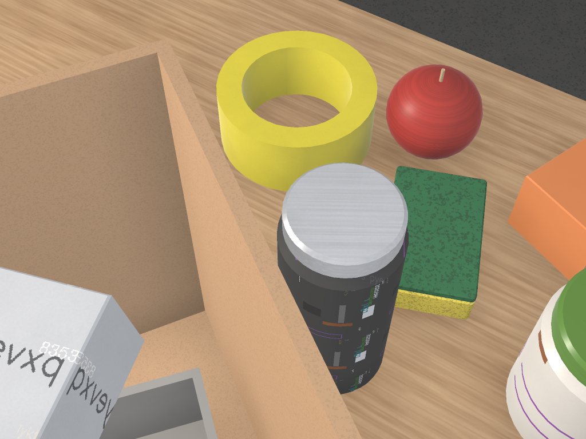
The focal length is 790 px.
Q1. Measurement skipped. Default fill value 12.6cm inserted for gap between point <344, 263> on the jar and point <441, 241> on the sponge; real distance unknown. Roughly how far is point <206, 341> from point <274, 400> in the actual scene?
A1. approx. 16.1cm

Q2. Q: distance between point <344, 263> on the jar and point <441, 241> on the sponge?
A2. approx. 16.3cm

